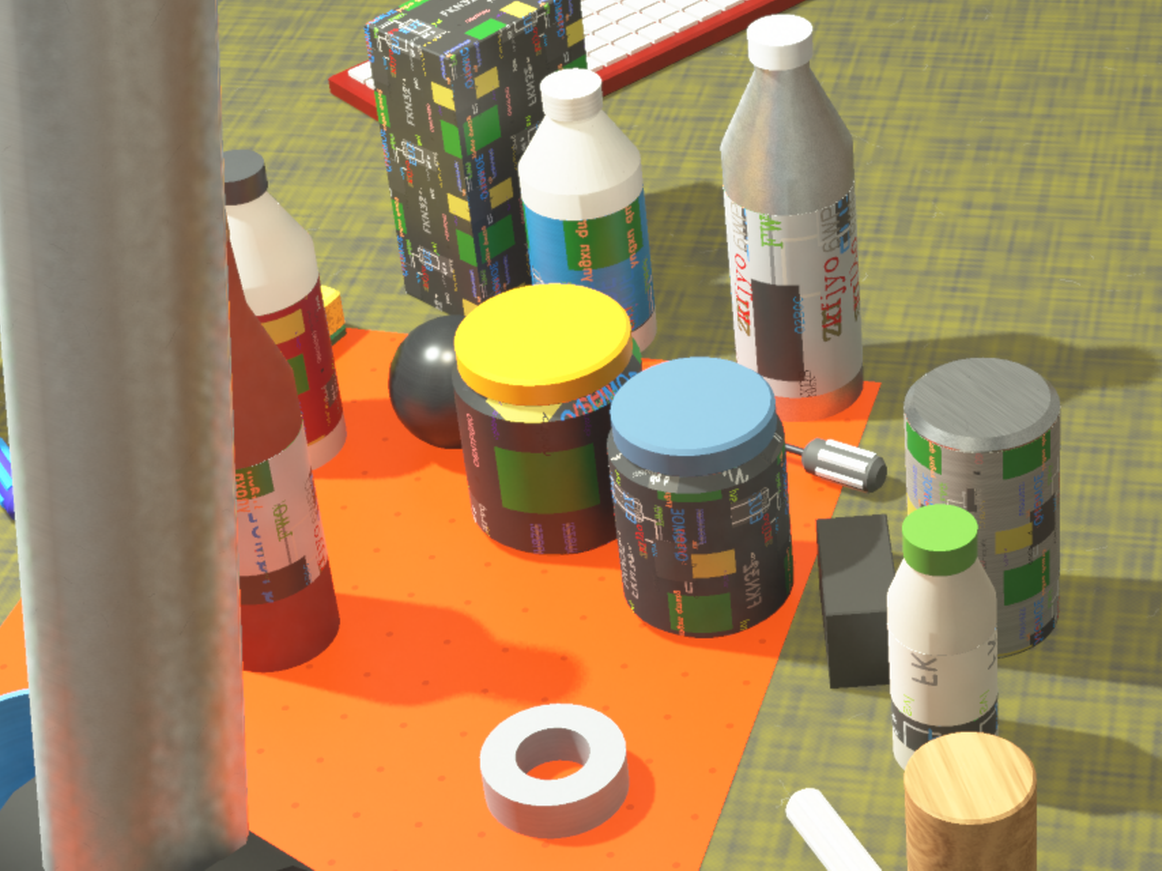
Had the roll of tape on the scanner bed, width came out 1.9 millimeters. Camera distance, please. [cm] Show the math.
1.9 millimeters can't be right, so I'll go by the picture.
Real span ~ 6.0 cm
Edge pixels: (483, 779), (626, 762)
Apparent span = sqrt((626 - 483)**2 + (779 - 762)**2) = 144 px
Focal length ~ 2720 px
Distance = focal length * real span / apparent span = 2720 * 6.0 / 144 = 113.3 cm
